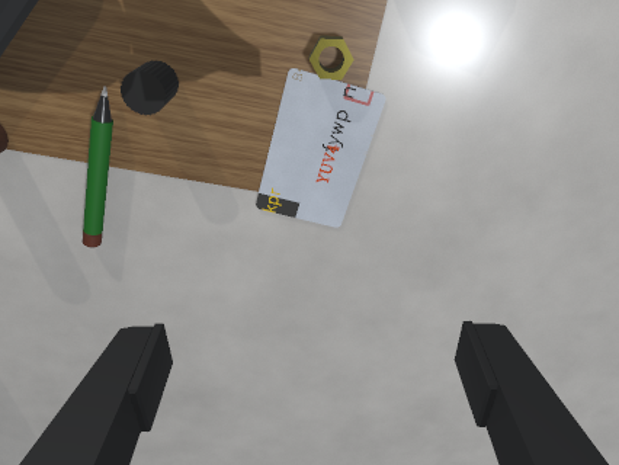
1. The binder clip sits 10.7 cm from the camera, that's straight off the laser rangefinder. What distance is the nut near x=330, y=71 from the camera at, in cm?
22.9
